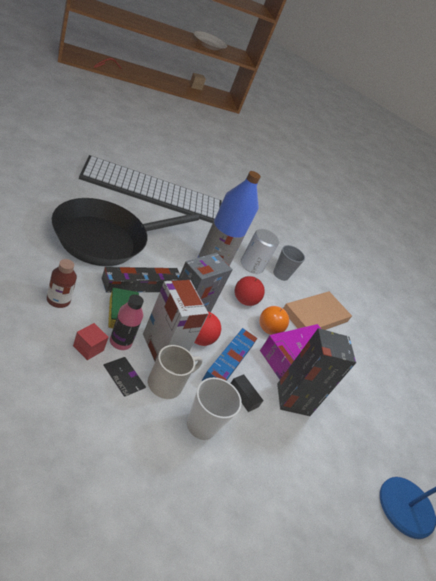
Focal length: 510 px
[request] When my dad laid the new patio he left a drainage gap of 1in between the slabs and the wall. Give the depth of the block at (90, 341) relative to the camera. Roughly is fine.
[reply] It's roughly 40in from the lens.
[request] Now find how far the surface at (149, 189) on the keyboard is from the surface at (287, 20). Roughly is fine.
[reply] 93in or so.
